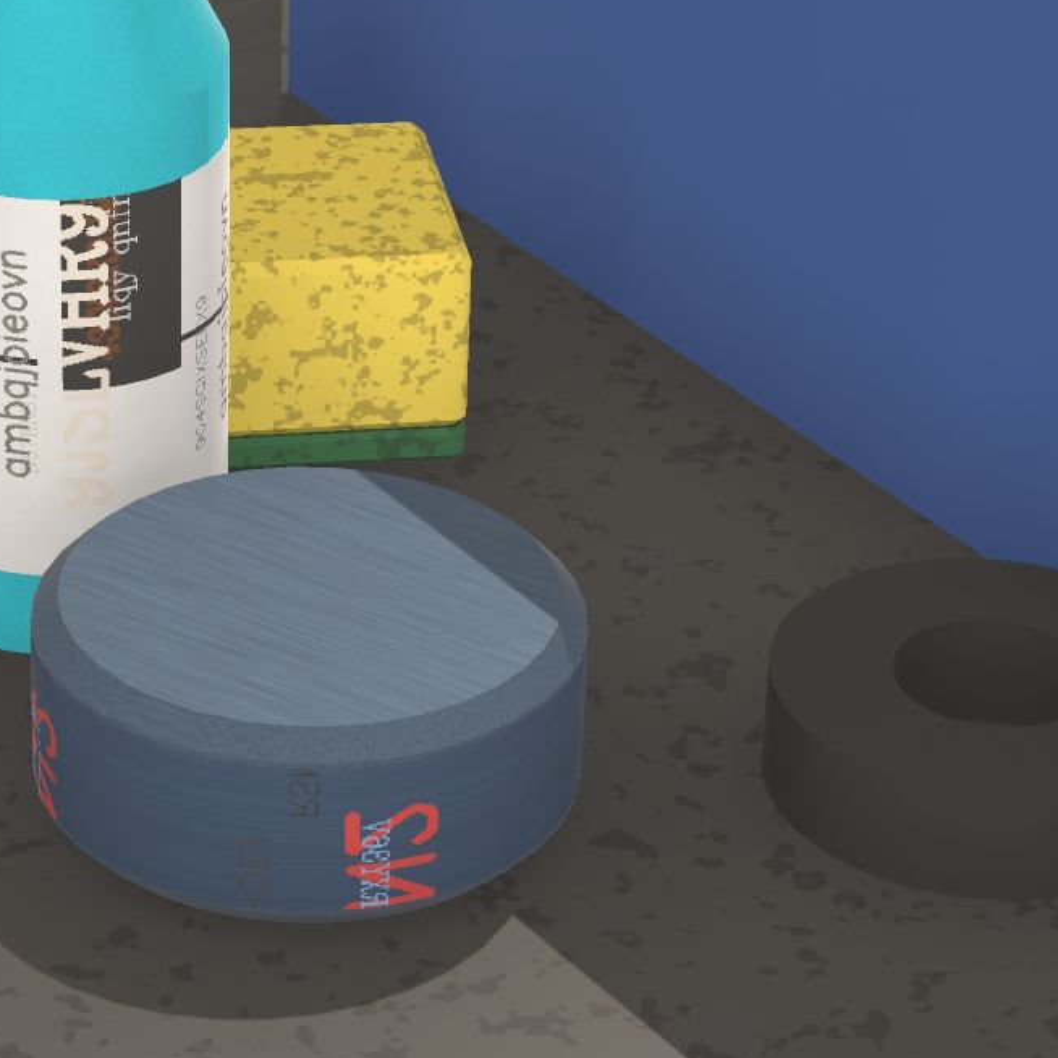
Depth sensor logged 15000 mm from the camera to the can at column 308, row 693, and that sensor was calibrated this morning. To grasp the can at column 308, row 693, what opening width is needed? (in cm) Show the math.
15000 mm can't be right, so I'll go by the picture.
Depth ≈ 73.0 cm
Edge pixels: (31, 694), (584, 694)
Span in the image = 584 - 31 = 553 px
Focal length ≈ 4820 px
True span = depth * span in the image / focal length = 73.0 * 553 / 4820 = 8.4 cm
